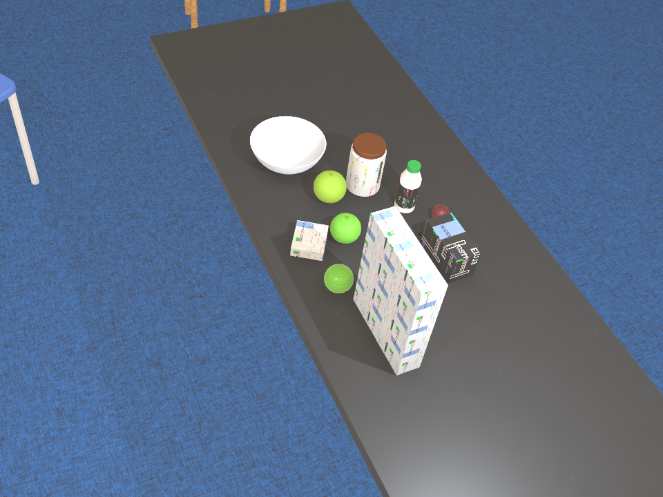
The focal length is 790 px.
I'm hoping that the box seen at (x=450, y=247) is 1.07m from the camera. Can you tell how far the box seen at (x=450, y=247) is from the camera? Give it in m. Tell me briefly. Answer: Close to 1.66m.
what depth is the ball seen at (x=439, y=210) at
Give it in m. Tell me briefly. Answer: Depth: 1.79m.
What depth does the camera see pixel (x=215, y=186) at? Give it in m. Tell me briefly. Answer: Maybe 3.04m.
